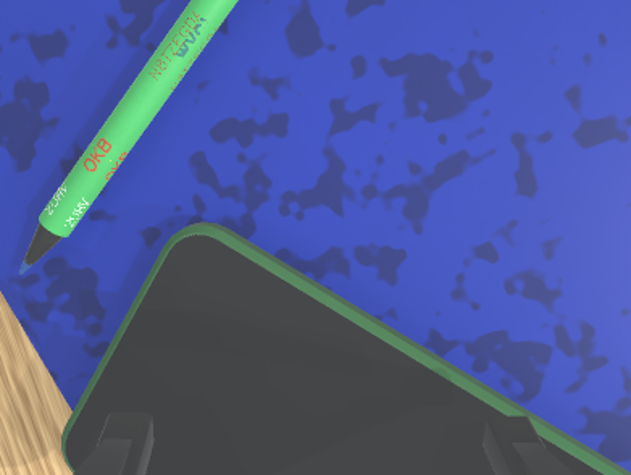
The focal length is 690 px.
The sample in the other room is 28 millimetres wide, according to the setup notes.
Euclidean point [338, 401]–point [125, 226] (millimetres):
67
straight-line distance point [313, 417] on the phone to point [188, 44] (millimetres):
90
